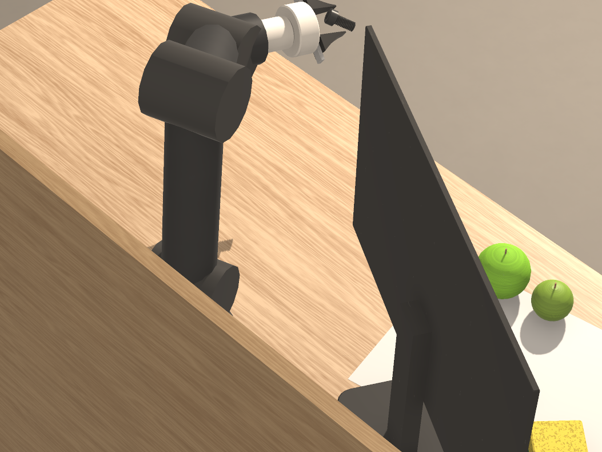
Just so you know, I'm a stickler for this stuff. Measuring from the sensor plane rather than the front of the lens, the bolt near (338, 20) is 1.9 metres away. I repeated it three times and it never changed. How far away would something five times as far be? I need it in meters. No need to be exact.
9.5 metres

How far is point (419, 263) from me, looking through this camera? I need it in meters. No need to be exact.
1.6 metres

